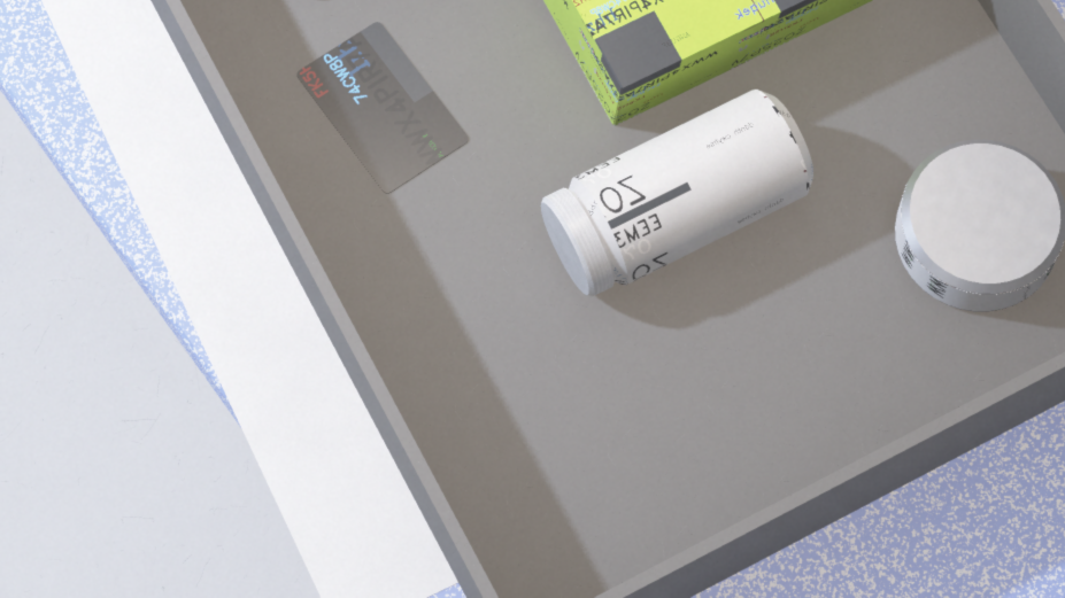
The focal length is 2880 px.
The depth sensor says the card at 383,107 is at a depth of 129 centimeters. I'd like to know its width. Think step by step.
Depth = 129.0 cm (as stated)
Edge pixels: (343, 136), (422, 77)
Span in the image = sqrt((422 - 343)**2 + (136 - 77)**2) = 99 px
True span = depth * span in the image / focal length = 129.0 * 99 / 2880 = 4.4 cm
